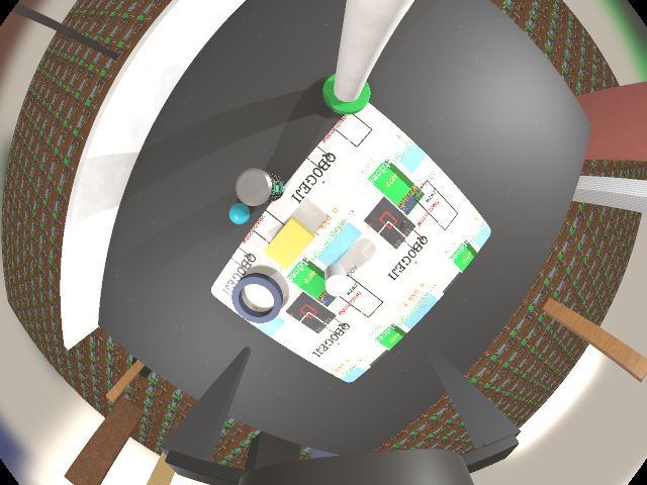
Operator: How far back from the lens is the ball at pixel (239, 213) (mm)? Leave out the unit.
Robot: 417
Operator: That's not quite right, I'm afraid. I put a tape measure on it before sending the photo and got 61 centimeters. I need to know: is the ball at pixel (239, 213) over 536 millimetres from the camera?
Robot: yep
